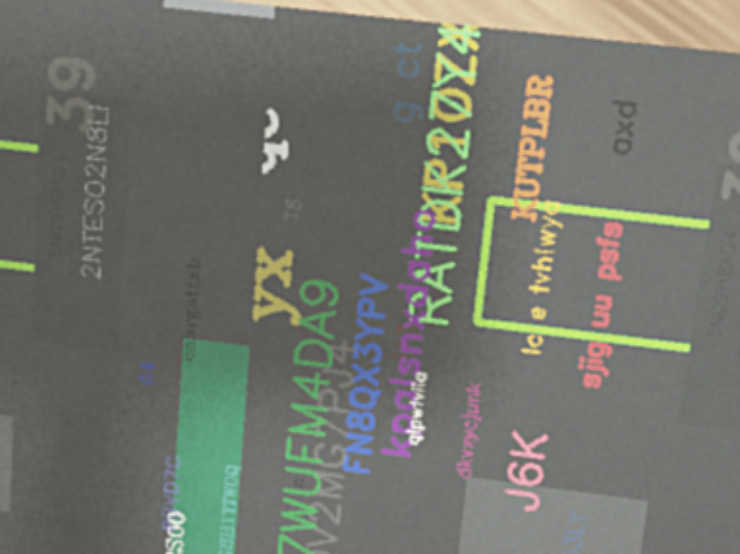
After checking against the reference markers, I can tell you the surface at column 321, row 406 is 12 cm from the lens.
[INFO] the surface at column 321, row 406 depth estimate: 12 cm
